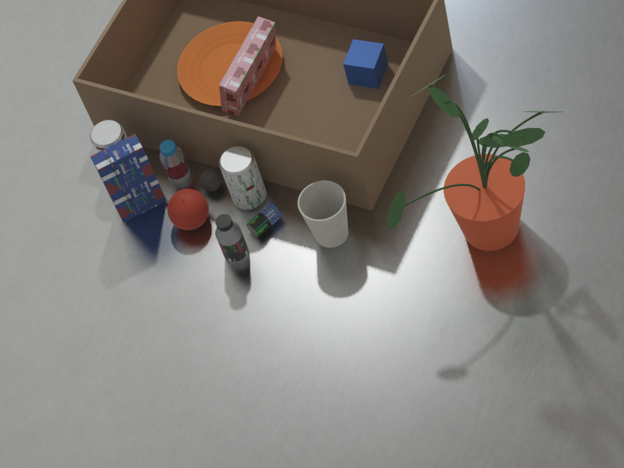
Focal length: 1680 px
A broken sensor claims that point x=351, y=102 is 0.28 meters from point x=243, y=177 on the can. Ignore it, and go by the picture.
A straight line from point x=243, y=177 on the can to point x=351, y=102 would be 0.31 meters long.
